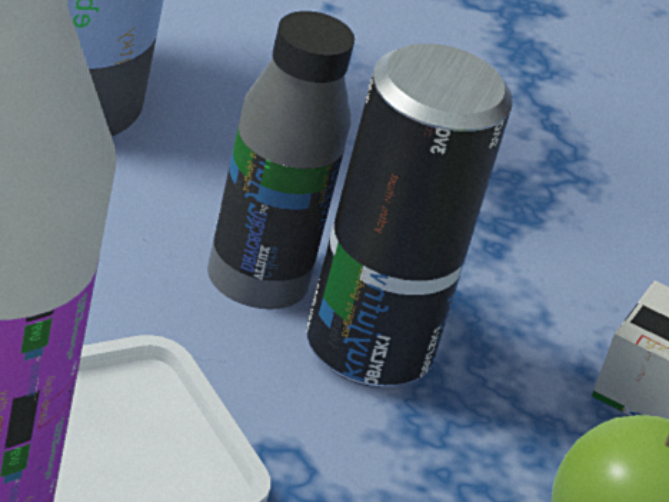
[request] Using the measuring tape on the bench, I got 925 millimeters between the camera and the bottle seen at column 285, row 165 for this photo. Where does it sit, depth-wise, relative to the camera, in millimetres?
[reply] 925 millimeters
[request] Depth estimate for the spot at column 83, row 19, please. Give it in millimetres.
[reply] 990 millimeters
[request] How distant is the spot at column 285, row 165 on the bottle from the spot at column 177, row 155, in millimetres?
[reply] 126 millimeters
